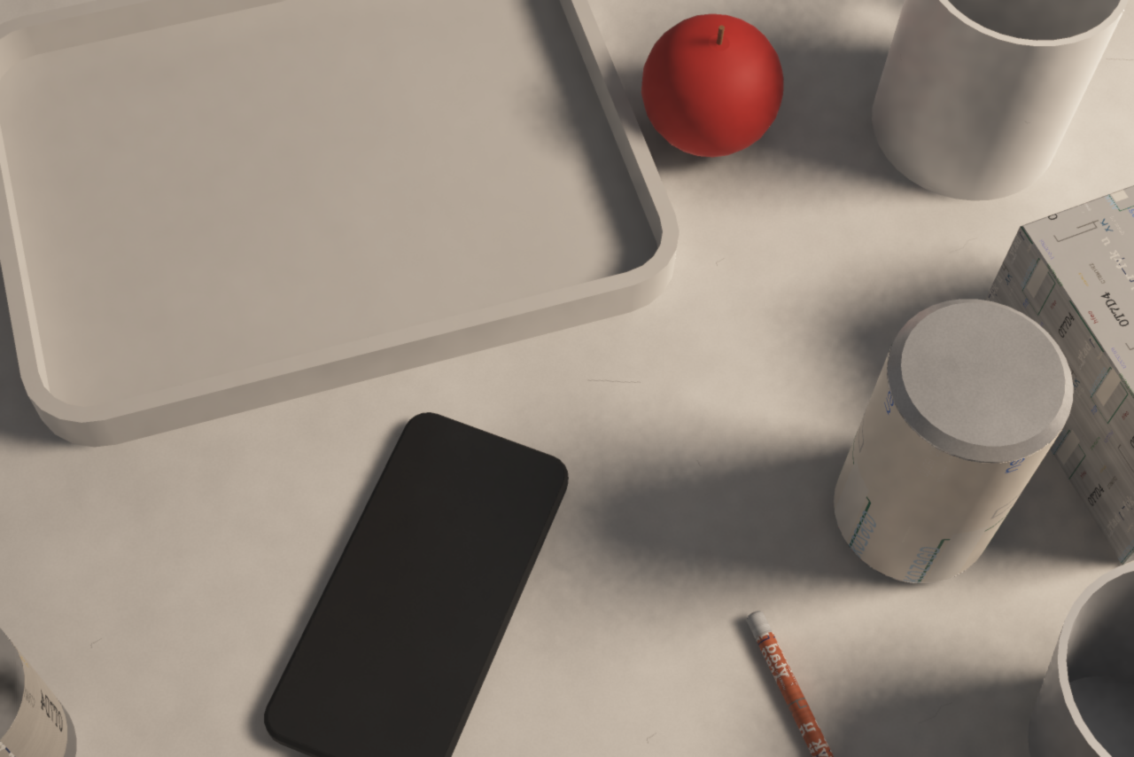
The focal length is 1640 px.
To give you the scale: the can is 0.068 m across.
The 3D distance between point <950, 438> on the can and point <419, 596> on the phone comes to 0.237 m.
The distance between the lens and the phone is 0.705 m.
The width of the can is 0.068 m.
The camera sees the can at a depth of 0.611 m.
